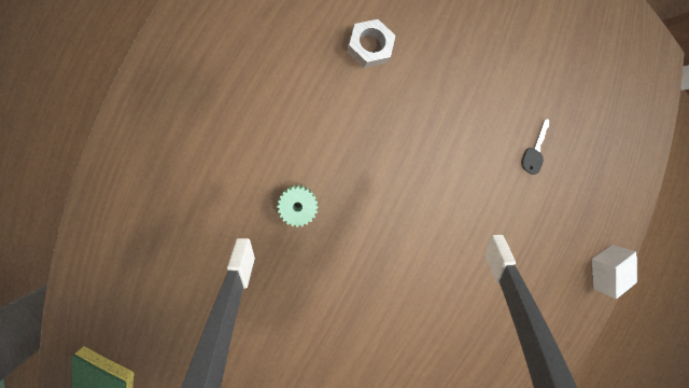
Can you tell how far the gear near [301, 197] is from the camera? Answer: 235 mm
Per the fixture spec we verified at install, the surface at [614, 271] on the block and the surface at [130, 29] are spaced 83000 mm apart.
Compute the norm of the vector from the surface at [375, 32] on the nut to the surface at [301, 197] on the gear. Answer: 139 mm
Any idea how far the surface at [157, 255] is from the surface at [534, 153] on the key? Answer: 339 mm
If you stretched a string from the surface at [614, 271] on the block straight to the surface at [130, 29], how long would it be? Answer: 83000 mm can't be right. It looks like about 1174 mm.
